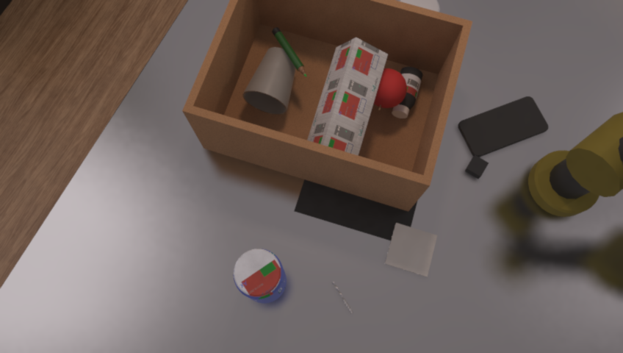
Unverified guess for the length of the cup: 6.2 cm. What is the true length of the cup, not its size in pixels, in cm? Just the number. 11.4
